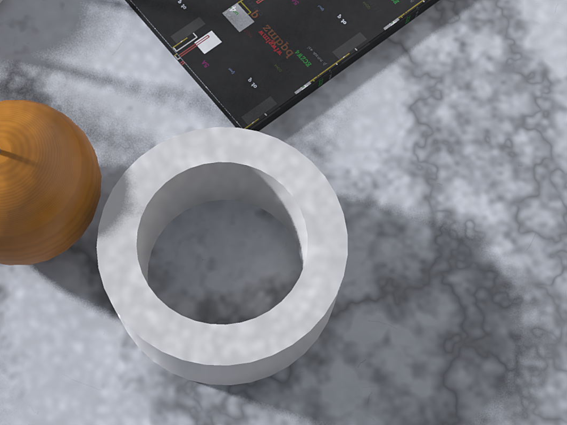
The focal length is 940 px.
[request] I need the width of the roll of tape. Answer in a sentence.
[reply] It measures about 0.11 m.
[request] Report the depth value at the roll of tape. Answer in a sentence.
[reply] The camera is 0.445 m from the roll of tape.
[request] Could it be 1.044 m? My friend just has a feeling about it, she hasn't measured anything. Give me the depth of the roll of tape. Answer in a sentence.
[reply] The camera is 0.445 m from the roll of tape.
